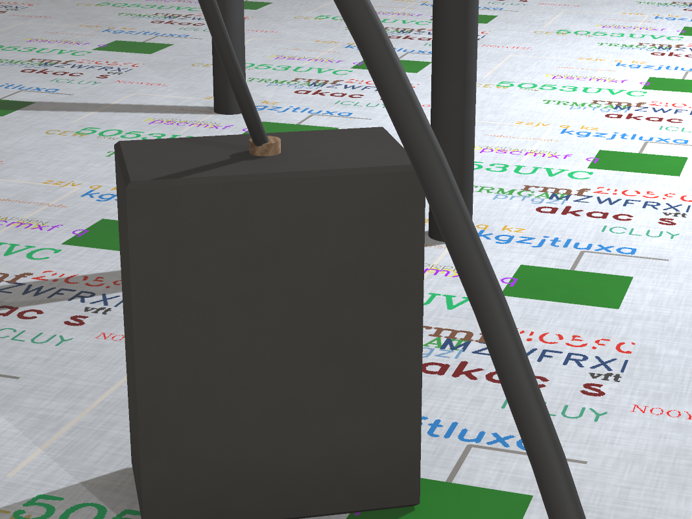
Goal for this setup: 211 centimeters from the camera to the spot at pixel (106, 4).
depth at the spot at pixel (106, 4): 178.1 centimeters.
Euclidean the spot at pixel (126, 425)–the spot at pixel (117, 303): 15.9 centimeters.
